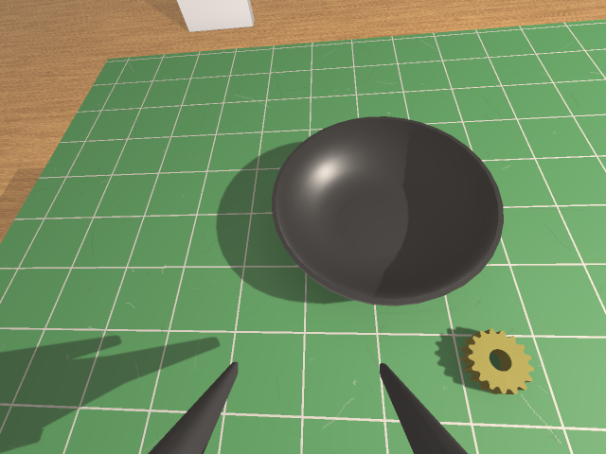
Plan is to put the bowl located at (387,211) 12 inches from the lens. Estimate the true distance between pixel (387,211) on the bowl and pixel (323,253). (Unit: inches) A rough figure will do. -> 3
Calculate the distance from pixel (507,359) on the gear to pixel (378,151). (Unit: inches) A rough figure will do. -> 7
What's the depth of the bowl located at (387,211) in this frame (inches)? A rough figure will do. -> 10
